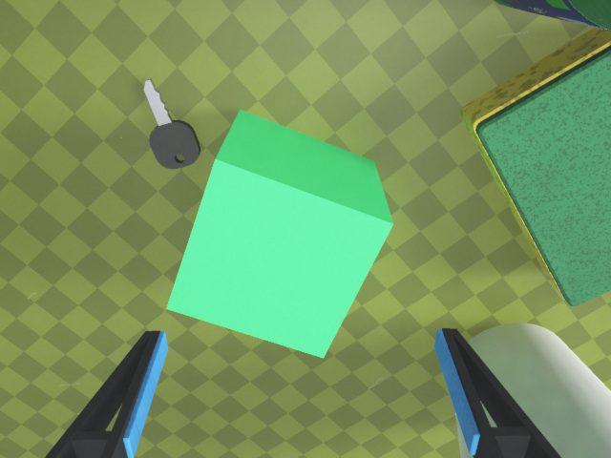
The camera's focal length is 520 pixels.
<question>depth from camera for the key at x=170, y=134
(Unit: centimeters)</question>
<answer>22 cm</answer>
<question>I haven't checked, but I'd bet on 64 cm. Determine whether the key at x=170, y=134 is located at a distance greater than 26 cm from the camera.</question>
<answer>no</answer>
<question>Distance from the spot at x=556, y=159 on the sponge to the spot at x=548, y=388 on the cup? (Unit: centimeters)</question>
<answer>9 cm</answer>
